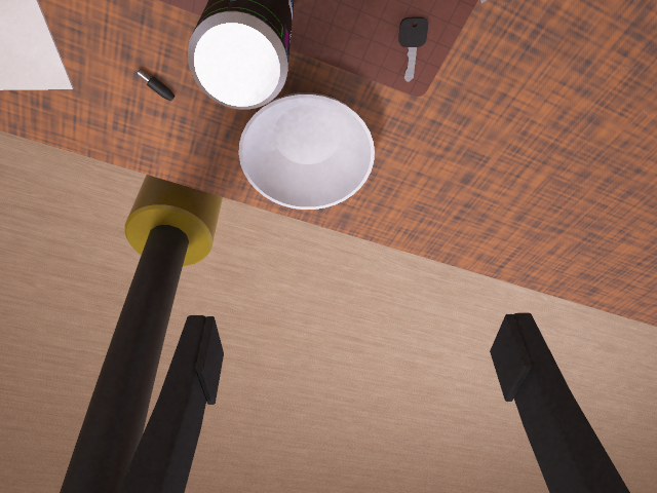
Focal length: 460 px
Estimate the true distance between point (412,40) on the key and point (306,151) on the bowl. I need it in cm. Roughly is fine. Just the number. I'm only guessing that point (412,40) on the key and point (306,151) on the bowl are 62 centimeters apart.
13
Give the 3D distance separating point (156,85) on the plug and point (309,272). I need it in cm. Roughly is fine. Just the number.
132
